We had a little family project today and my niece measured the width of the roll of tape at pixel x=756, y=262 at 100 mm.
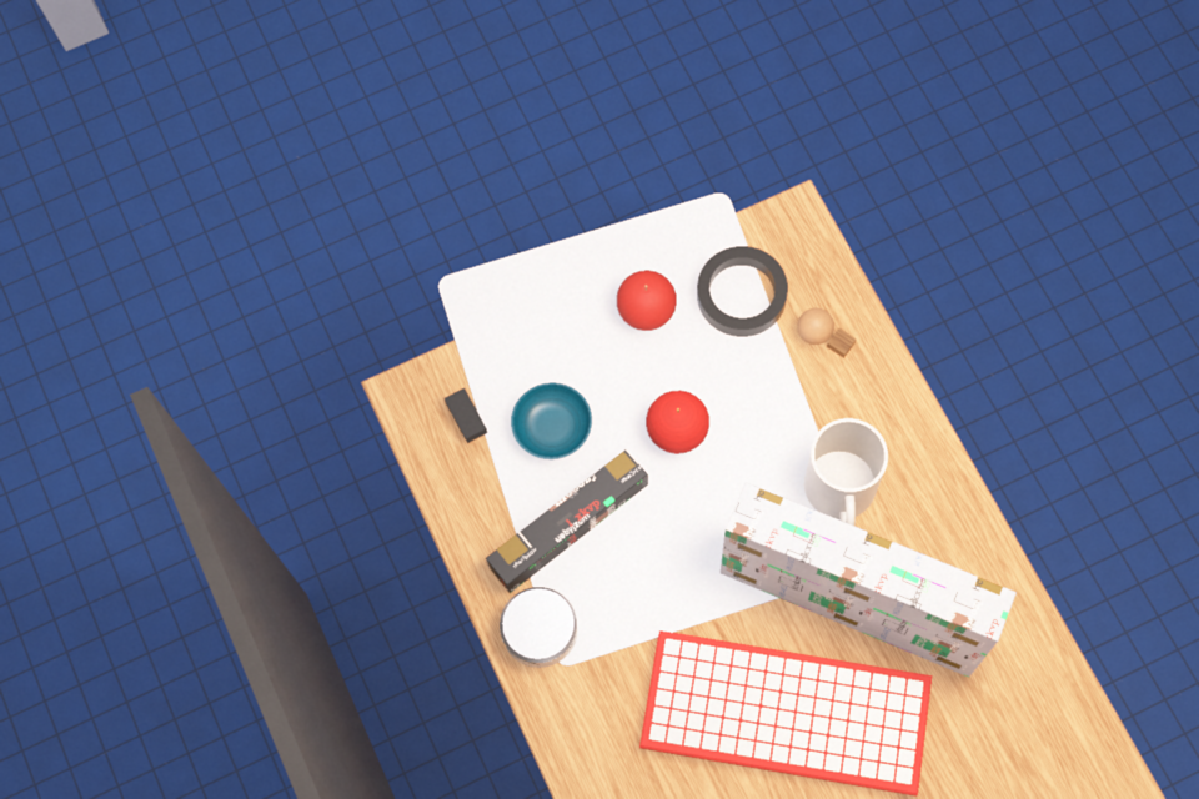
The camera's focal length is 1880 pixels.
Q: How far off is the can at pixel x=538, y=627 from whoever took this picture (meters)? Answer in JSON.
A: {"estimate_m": 1.96}
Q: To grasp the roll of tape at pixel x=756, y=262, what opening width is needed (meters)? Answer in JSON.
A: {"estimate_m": 0.1}
